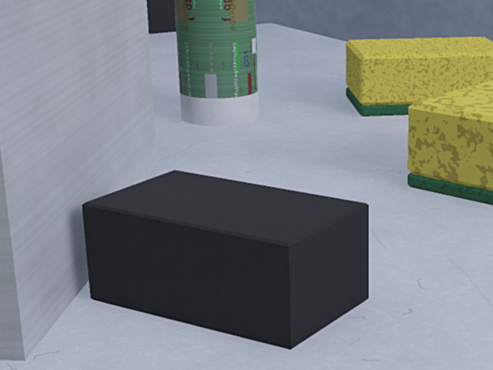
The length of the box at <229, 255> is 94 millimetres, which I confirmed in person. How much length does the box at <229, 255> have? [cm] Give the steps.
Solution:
Real size ≈ 9.4 cm (given)
So the length is 9.4 cm.
